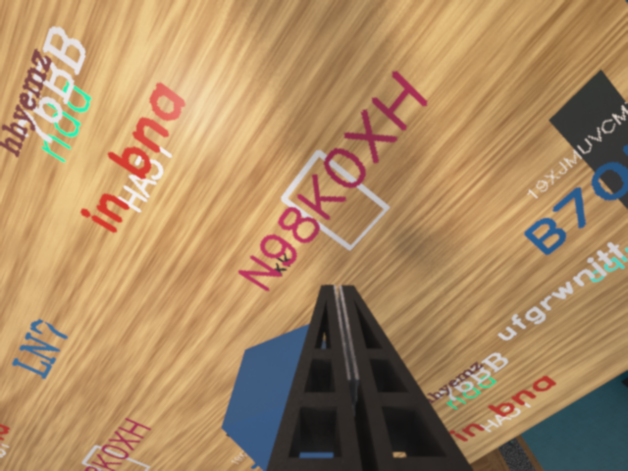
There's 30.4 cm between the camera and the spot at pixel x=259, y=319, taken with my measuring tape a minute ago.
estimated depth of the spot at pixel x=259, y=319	30.4 cm.
